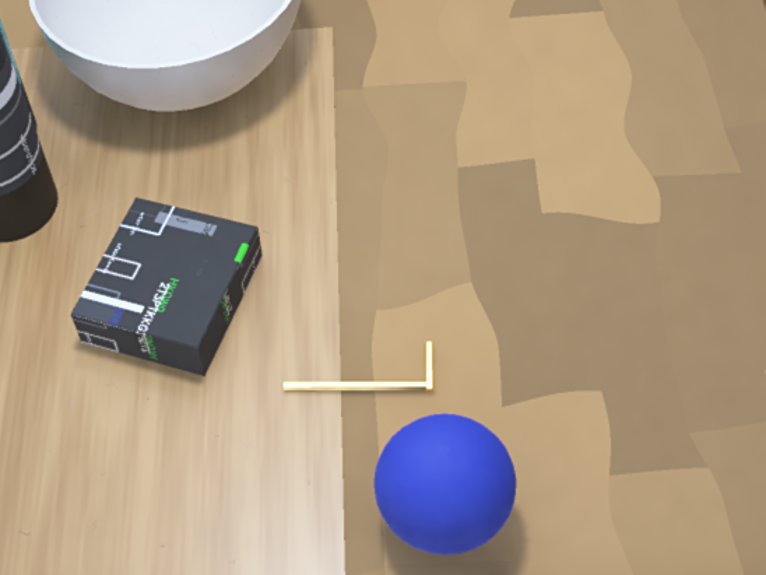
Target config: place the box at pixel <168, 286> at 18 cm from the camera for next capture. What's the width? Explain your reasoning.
Distance from the camera ≈ 68.2 cm
Edges: (105, 253), (234, 315)
Apparent size = √((234 − 105)² + (315 − 253)²) = 143 px
Focal length ≈ 1230 px
Physical size = distance from the camera × apparent size / focal length = 68.2 × 143 / 1230 = 7.9 cm
